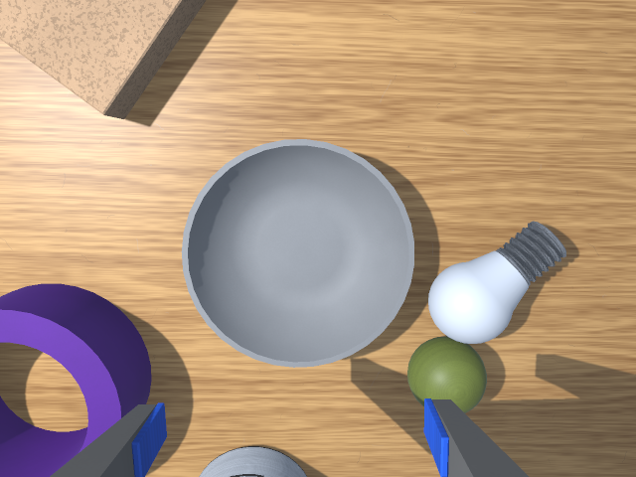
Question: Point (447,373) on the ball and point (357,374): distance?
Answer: The distance is about 6.1 centimetres.

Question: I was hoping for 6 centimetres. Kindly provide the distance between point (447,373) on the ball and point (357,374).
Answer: About 6.1 centimetres.

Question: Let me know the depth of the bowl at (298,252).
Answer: Around 27.3 centimetres.

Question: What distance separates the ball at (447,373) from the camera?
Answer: Estimated at 25 centimetres.

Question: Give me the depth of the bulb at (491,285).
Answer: Its depth is about 24.4 centimetres.

